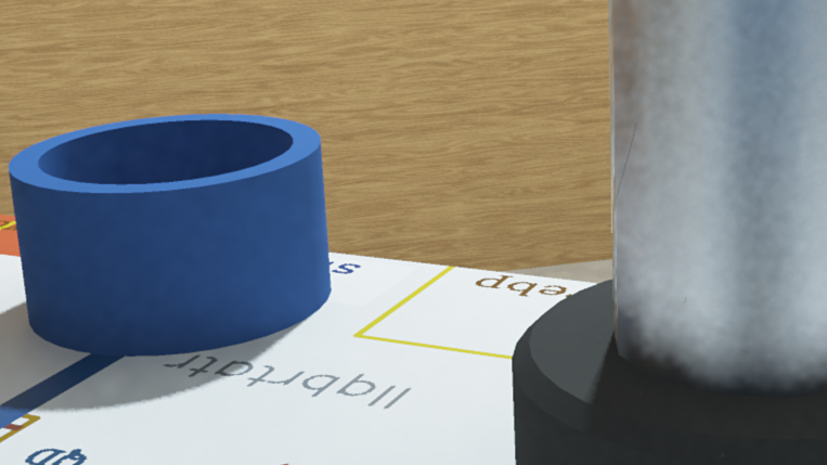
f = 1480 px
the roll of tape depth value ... 40.9 centimeters
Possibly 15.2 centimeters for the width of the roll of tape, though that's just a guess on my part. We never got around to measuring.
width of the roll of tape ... 8.9 centimeters
